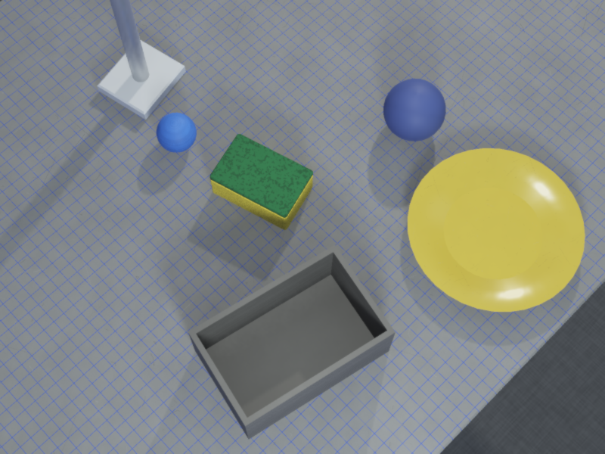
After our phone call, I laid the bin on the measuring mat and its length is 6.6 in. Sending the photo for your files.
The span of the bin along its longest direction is 6.6 in.
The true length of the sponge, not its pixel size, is 3.8 in.
